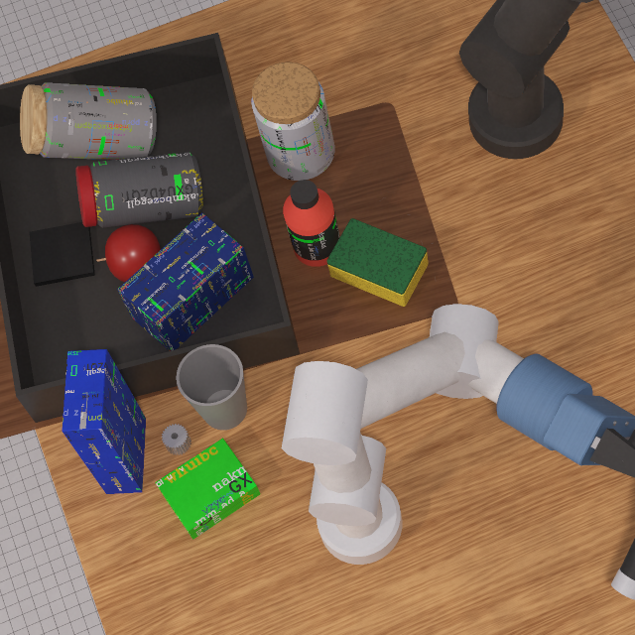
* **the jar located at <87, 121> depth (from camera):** 1.8 metres
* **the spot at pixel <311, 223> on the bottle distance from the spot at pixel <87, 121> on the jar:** 0.3 metres
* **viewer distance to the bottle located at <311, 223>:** 1.8 metres
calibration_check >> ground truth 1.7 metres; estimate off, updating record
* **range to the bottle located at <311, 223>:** 1.7 metres
